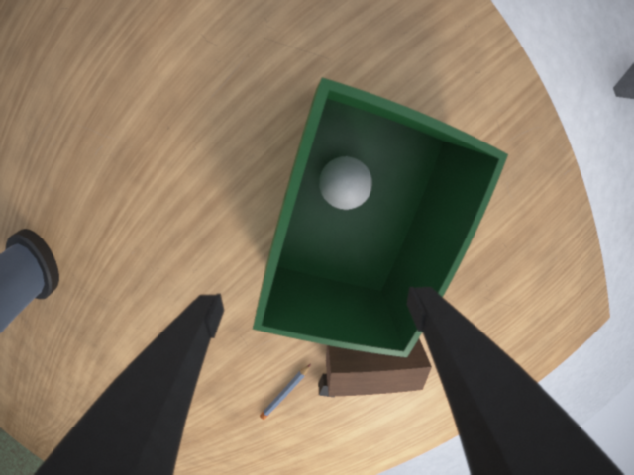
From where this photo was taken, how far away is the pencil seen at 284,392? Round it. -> Around 34 cm.
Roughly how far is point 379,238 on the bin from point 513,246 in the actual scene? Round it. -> Around 16 cm.
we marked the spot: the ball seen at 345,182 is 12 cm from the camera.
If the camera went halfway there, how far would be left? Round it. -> 6 cm.
